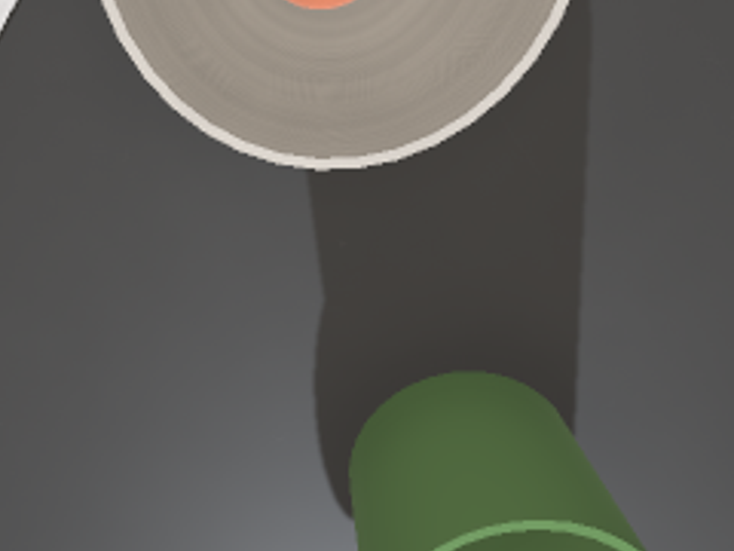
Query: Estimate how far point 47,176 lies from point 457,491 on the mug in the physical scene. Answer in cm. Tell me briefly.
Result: It comes to 16.8 cm.
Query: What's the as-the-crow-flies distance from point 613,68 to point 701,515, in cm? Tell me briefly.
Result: ~17.9 cm
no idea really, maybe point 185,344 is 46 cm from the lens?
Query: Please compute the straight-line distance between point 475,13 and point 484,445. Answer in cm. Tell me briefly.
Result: Roughly 12.9 cm in a straight line.
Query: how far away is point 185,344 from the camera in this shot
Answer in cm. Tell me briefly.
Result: I'd say 29.3 cm.
